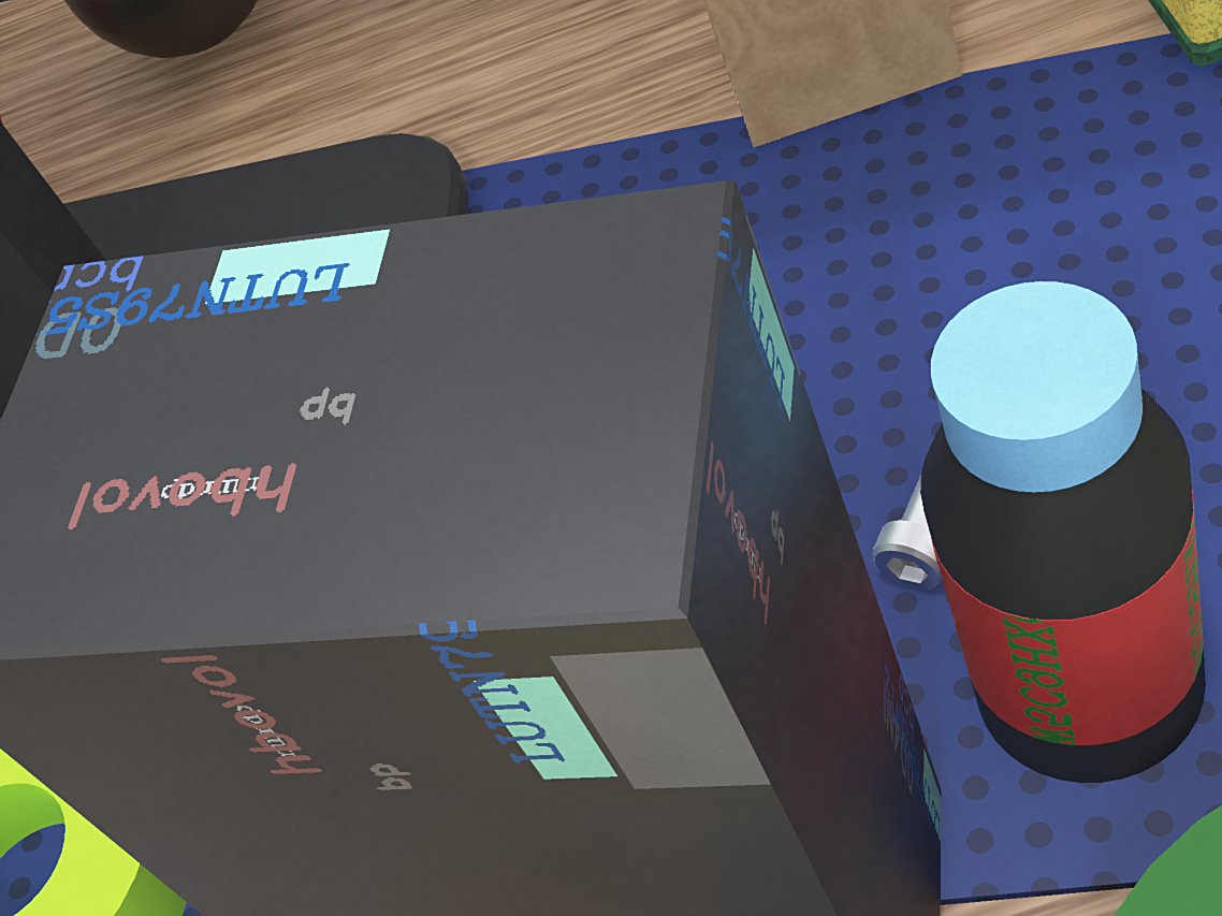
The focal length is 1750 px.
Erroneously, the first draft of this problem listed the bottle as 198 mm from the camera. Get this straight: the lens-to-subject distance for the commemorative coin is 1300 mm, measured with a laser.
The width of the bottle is 41 mm.
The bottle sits 263 mm from the camera.
